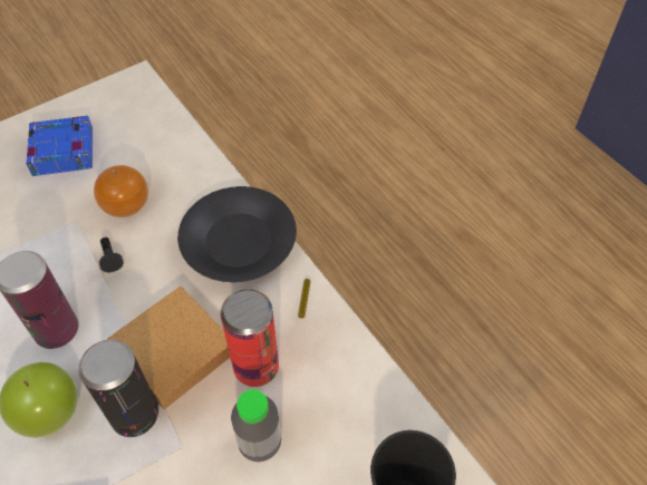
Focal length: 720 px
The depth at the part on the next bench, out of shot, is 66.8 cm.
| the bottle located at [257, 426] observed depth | 71.3 cm |
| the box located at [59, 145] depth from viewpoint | 100.1 cm |
